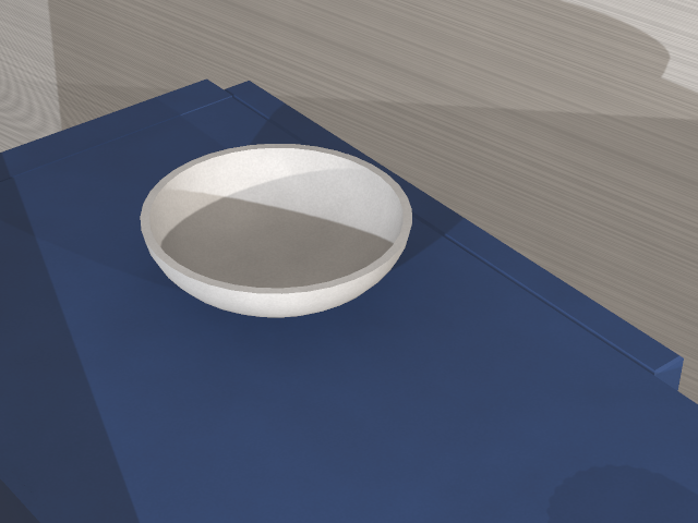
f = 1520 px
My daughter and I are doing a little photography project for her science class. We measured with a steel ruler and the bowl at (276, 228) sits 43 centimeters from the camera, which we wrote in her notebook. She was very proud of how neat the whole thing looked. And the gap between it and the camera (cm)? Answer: 43 centimeters
